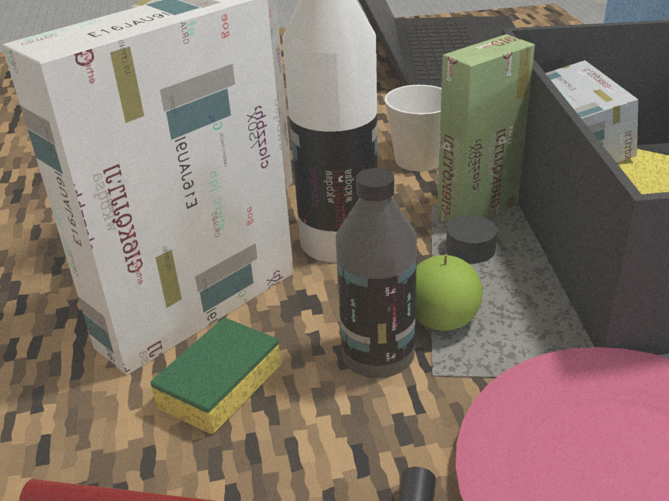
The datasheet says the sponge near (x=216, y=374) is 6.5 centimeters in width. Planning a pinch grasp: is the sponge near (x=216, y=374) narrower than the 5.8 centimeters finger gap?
No.

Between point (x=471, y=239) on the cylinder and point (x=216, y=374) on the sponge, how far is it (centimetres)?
29.1 centimeters.

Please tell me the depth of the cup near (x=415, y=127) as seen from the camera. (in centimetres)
89.1 centimeters.

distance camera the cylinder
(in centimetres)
76.8 centimeters.

